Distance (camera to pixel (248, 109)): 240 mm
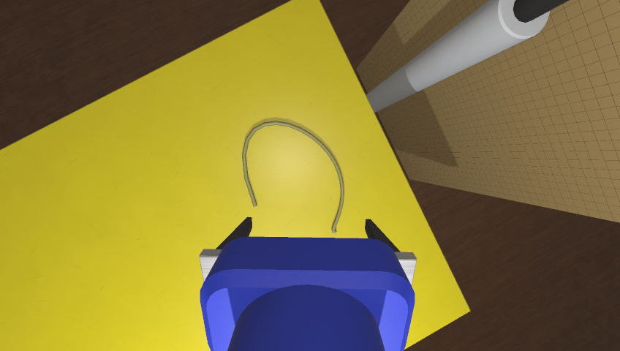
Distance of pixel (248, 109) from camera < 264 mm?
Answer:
yes
